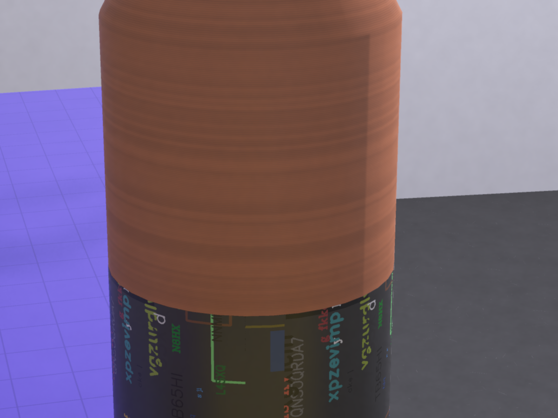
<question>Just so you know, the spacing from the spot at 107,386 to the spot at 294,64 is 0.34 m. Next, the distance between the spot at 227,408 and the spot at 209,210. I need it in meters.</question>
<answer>0.057 m</answer>
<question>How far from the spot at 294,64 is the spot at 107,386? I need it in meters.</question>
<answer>0.34 m</answer>
